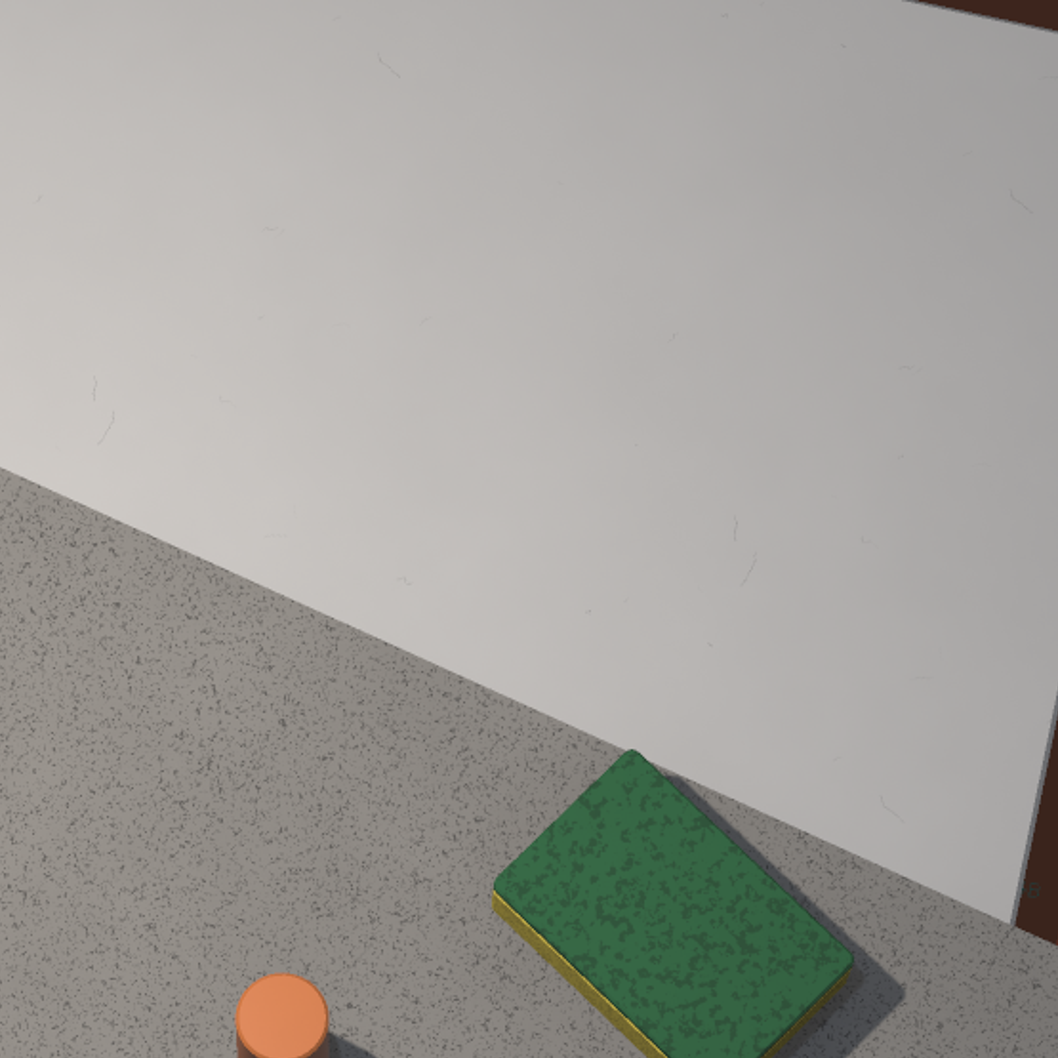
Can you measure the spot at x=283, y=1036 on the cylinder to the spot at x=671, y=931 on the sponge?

Approx. 0.5 ft

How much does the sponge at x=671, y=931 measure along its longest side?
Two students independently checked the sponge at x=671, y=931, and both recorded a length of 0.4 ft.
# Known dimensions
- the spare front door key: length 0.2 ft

0.4 ft

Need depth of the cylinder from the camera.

Approx. 7.1 ft

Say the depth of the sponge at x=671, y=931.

Approx. 7.2 ft

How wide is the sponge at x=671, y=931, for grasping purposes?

Approx. 0.3 ft

